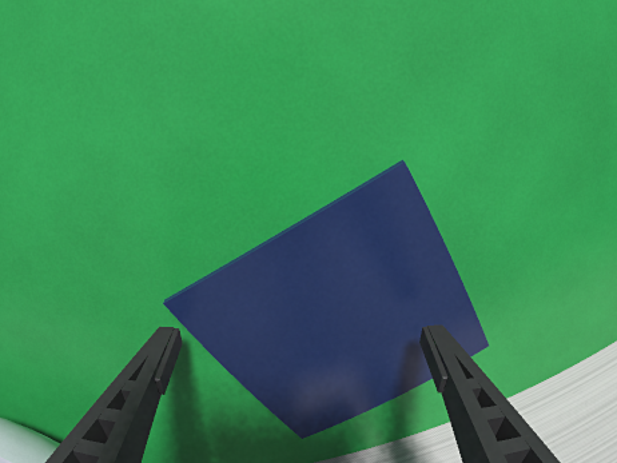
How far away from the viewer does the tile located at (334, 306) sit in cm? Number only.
11.4
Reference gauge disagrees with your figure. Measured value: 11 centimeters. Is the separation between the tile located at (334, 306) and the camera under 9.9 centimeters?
No
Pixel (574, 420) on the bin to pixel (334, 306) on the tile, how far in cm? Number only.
10.8
